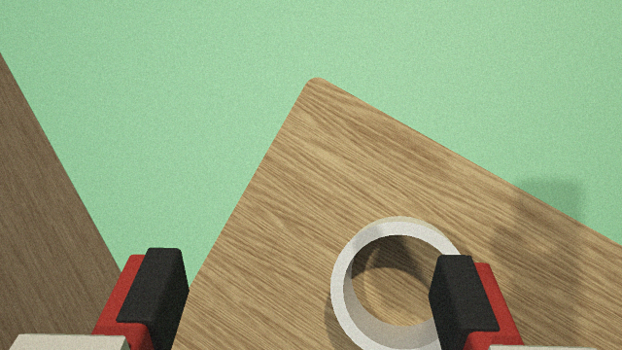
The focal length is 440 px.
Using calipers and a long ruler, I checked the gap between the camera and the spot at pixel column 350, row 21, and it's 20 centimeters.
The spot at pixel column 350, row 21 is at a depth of 20 centimeters.
